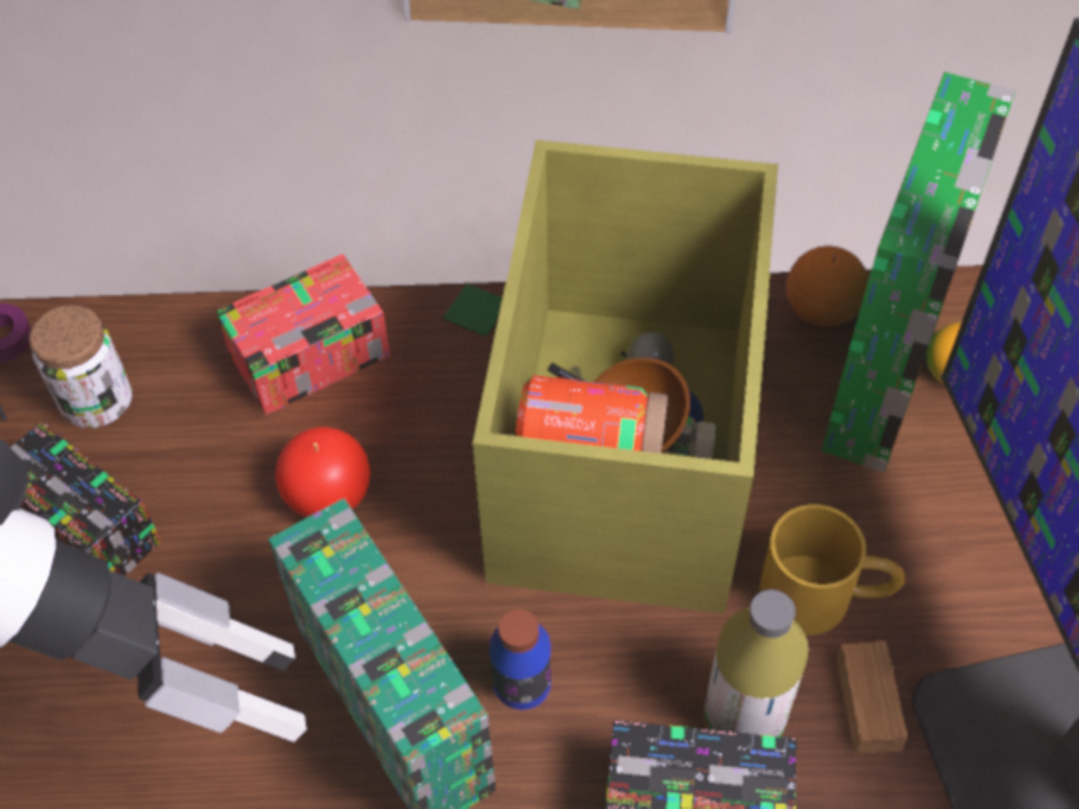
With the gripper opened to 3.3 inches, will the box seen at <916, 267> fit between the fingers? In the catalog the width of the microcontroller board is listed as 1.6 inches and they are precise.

yes

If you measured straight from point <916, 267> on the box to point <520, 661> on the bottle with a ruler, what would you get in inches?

~16.3 inches

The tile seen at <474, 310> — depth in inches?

~55.2 inches

